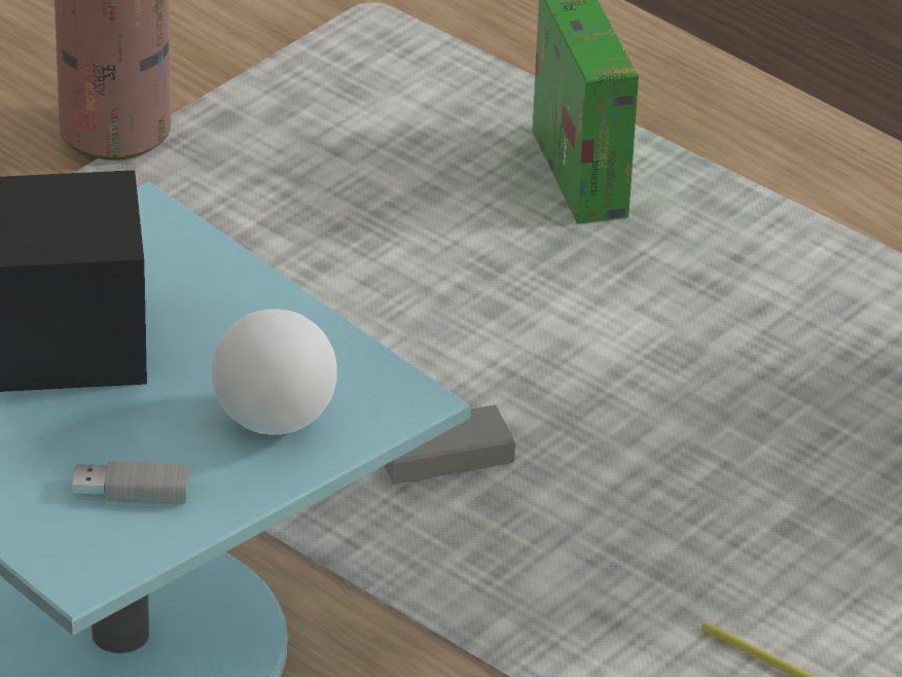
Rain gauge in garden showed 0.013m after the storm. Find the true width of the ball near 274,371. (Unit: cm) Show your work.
Distance from the camera ≈ 143.0 cm
Edge pixels: (222, 337), (326, 406)
Span in the image = √((326 − 222)² + (406 − 337)²) = 125 px
Focal length ≈ 3870 px
Actual span = distance from the camera × span in the image ÷ focal length = 143.0 × 125 ÷ 3870 = 4.6 cm
